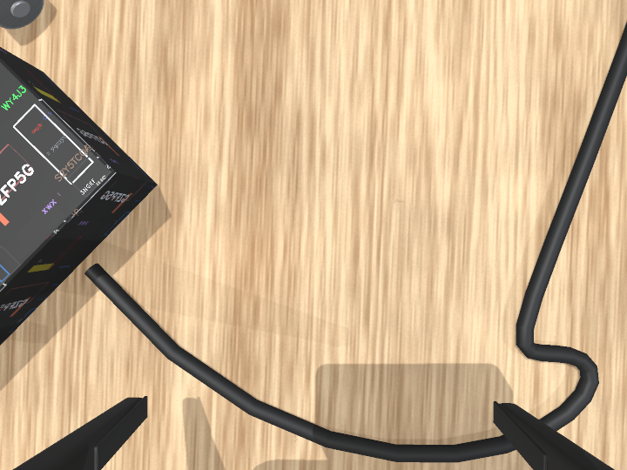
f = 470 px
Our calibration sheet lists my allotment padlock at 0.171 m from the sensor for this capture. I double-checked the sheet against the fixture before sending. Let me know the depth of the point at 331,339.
roughly 0.19 m

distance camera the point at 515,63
roughly 0.189 m

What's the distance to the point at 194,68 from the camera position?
roughly 0.19 m

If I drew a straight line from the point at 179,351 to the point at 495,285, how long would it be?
roughly 0.13 m

